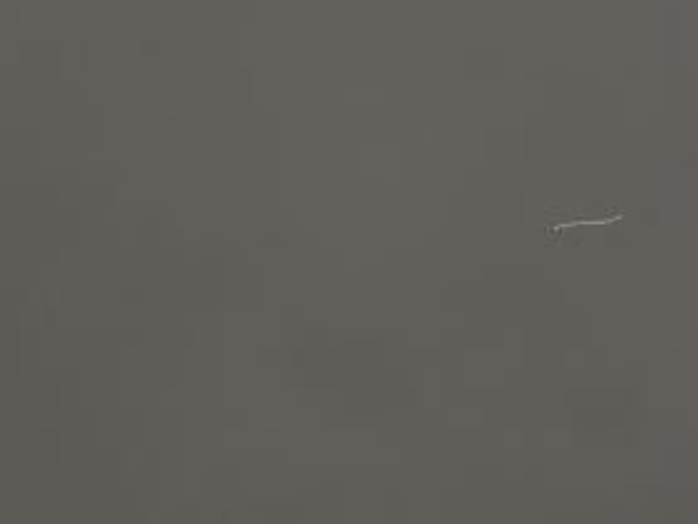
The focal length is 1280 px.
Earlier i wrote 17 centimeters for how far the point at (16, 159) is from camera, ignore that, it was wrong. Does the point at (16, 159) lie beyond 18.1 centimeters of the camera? Yes
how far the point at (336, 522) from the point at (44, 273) It comes to 7.6 centimeters.
